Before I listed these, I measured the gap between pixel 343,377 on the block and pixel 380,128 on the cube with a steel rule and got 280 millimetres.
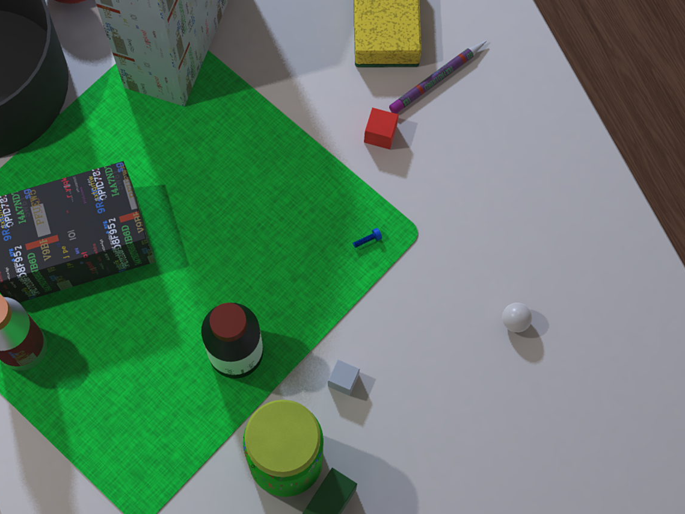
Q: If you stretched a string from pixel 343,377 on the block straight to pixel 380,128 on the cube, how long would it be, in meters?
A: 0.28 meters
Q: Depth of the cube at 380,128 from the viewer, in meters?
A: 1.308 meters
